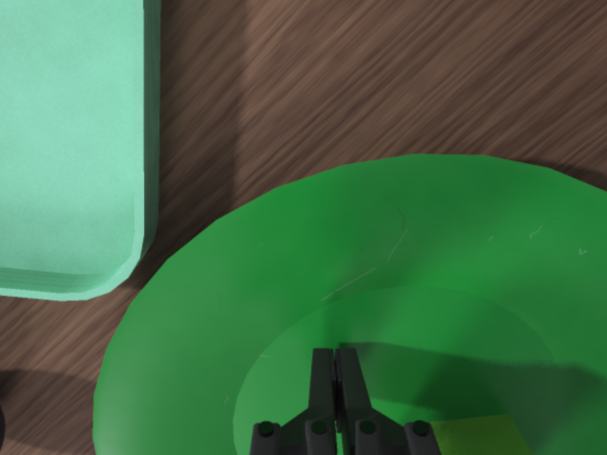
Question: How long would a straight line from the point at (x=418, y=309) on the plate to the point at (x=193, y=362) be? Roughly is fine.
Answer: The distance is about 9 cm.

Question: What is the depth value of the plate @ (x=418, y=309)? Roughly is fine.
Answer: Looks like 16 cm.

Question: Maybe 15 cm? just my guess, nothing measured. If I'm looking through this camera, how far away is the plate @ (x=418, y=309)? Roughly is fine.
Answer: It's roughly 16 cm from the lens.

